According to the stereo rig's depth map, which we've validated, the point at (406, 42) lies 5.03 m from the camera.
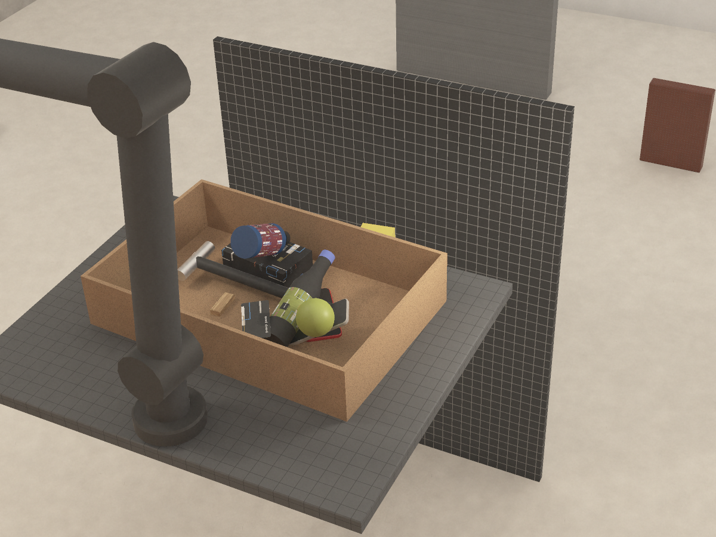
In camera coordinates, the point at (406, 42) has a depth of 5.03 m.
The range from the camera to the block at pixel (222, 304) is 2.39 m.
